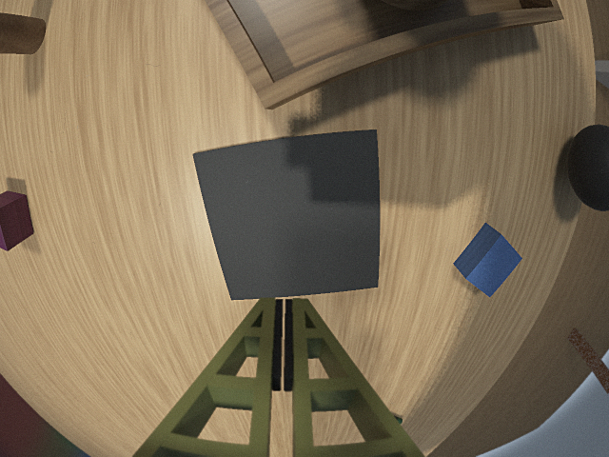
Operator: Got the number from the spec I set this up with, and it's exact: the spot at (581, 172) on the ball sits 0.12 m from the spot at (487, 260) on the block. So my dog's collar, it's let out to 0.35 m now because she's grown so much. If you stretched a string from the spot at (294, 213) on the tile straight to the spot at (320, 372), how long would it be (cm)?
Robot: 18.8 cm
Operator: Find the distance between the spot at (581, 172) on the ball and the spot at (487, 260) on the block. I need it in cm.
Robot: From what you told me, 12 cm.
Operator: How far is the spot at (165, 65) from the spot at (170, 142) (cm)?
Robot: Straight line: 5.7 cm.
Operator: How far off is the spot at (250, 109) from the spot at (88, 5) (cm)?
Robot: Straight line: 18 cm.
